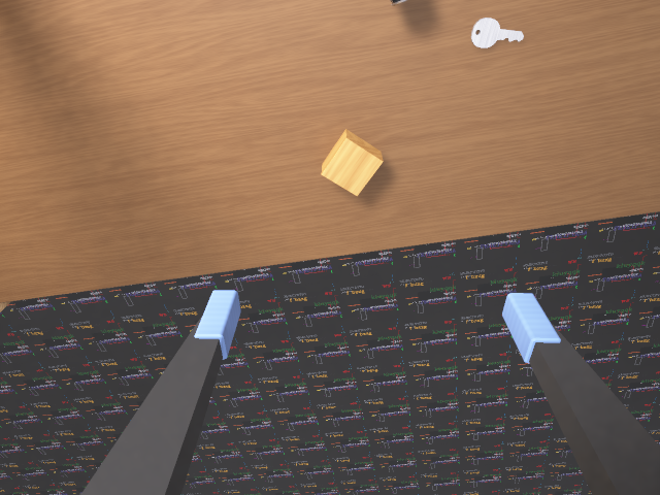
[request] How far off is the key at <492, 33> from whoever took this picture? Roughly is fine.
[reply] 35 cm.
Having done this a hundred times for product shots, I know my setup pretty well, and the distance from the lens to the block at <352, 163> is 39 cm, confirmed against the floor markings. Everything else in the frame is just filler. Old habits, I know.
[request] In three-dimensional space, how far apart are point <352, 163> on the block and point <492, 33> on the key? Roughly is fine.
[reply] 16 cm.
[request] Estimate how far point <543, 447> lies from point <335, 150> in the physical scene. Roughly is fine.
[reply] 217 cm.
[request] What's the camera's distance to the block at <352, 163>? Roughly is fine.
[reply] 39 cm.
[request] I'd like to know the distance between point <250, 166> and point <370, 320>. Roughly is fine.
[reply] 124 cm.
